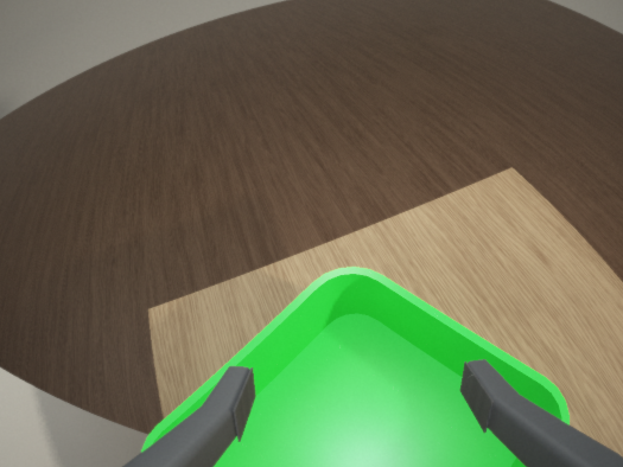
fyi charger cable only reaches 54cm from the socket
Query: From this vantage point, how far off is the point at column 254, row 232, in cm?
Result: 132.5cm.
